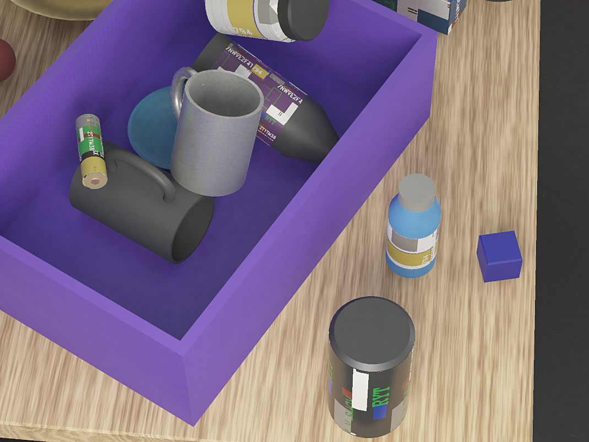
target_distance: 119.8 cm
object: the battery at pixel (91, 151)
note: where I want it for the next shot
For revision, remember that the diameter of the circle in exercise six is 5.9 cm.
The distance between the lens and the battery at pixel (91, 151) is 131.1 cm.
